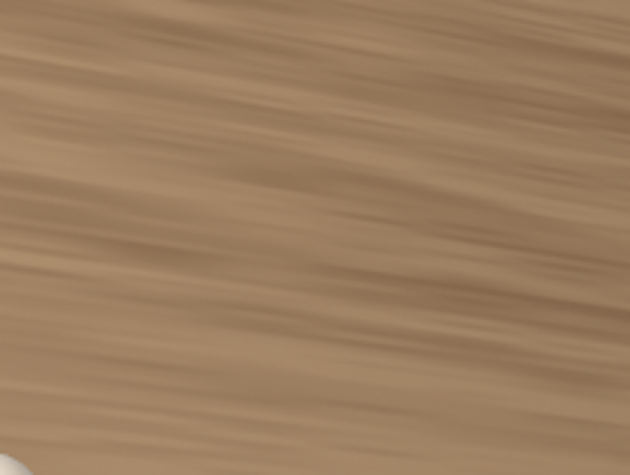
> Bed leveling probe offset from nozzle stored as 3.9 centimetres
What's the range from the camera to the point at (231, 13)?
about 29.8 centimetres
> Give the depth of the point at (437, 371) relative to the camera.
about 28.3 centimetres
